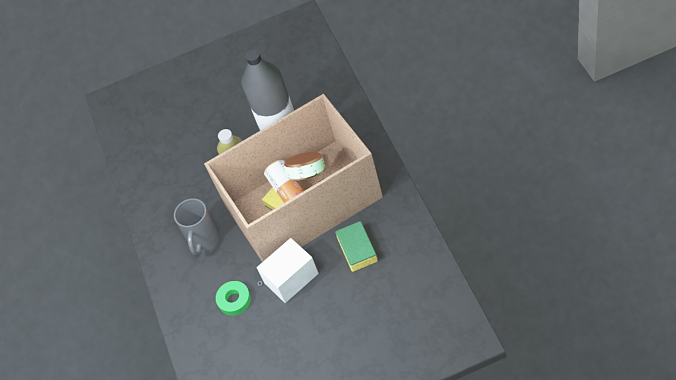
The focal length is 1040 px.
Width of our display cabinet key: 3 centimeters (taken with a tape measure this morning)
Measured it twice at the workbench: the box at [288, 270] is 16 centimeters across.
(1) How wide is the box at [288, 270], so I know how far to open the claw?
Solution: 16 centimeters
